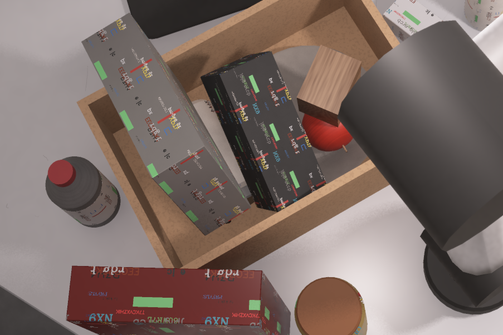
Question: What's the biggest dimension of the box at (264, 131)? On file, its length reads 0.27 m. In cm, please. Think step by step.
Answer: Actual span ≈ 27.0 cm (given)
No estimate is needed, so the answer is 27.0 cm.
